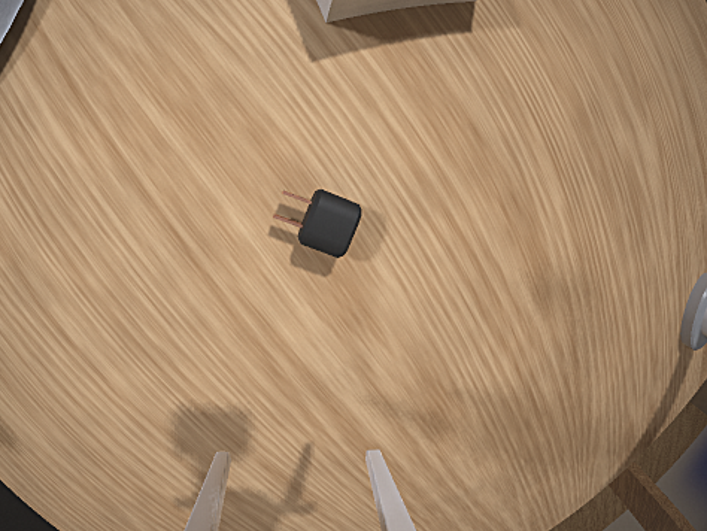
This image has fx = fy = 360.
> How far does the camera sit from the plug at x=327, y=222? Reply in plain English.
Relative to the camera, the plug at x=327, y=222 sits at a depth of 16.7 cm.
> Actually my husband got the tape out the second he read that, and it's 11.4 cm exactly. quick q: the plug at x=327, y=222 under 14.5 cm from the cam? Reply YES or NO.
YES
